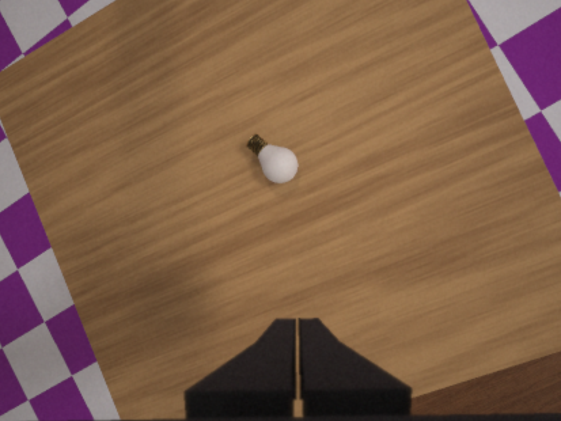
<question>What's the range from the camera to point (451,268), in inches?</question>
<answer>~9.3 inches</answer>
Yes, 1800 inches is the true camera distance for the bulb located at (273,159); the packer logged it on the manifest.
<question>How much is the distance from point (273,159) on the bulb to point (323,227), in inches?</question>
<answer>~2.8 inches</answer>
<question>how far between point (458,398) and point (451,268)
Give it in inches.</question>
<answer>~38.2 inches</answer>
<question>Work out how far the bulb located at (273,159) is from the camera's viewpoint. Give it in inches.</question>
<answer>About 9.2 inches, going by the photo. Is 1800 inches a typo?</answer>
